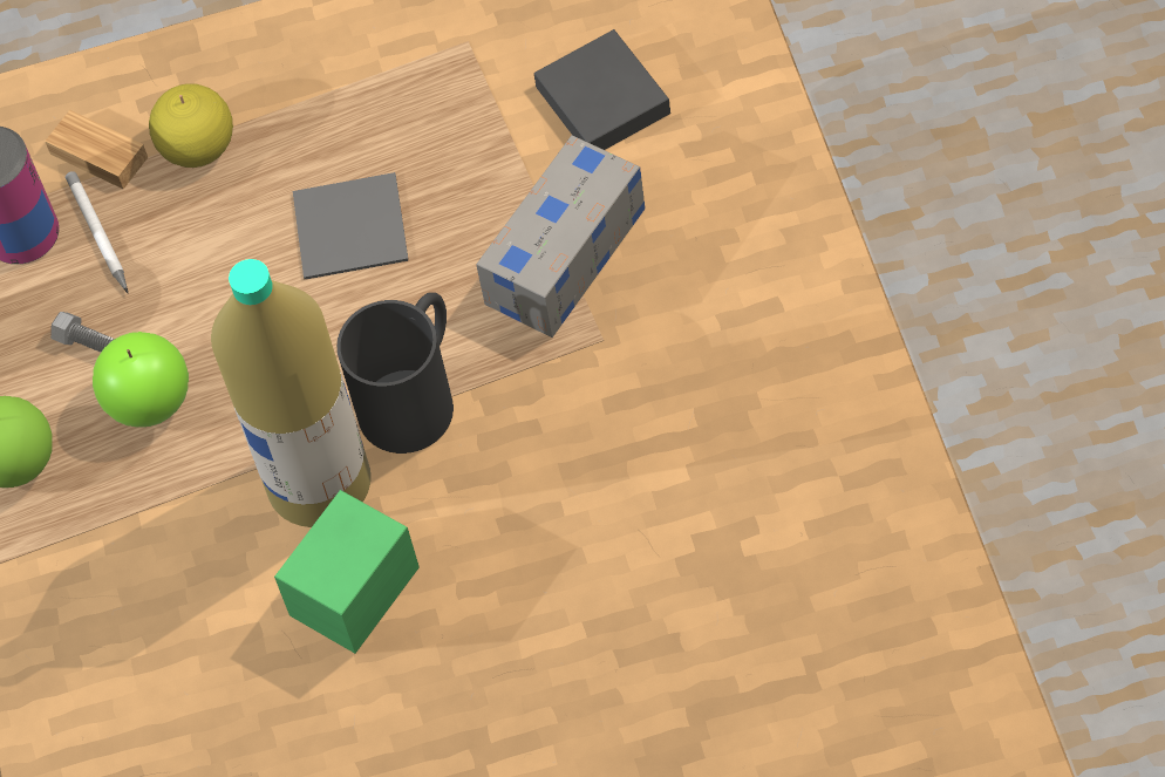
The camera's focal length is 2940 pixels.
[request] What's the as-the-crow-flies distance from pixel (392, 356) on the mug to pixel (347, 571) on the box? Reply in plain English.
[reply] Straight-line distance, pixel (392, 356) on the mug to pixel (347, 571) on the box: 23 cm.
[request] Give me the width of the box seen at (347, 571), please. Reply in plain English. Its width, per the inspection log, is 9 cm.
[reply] The physical width of the box seen at (347, 571) comes out to 9 cm.
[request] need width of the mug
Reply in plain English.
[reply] The mug has a width of 8 cm.
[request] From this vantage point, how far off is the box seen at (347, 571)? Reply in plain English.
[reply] Measured from the camera, the box seen at (347, 571) is 227 cm away.
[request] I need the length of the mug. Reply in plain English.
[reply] The longest visible dimension of the mug is 13 cm.
